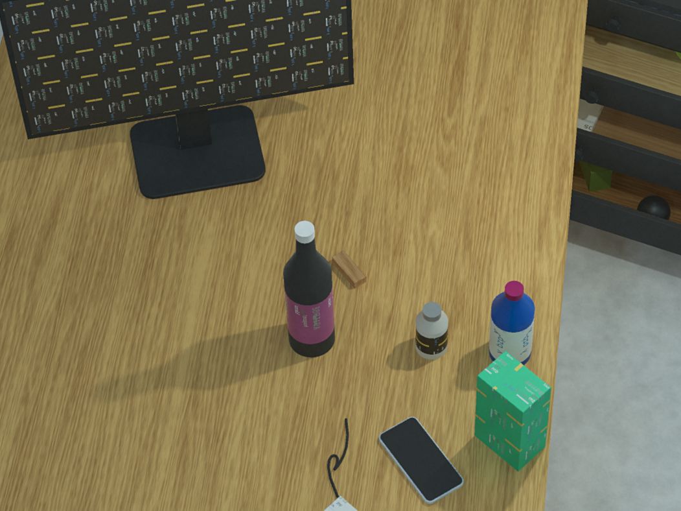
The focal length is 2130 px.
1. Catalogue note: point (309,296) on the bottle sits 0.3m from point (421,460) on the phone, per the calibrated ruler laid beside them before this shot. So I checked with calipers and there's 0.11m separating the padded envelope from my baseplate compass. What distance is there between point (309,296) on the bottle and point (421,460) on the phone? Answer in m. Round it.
0.3m.
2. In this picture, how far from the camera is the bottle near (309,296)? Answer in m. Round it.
3.2m.
